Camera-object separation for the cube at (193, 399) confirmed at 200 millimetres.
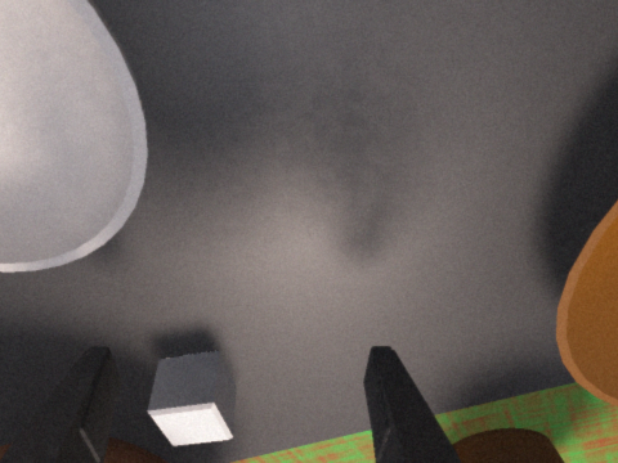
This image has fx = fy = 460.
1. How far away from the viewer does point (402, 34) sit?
135 millimetres
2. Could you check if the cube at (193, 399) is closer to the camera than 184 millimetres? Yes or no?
No
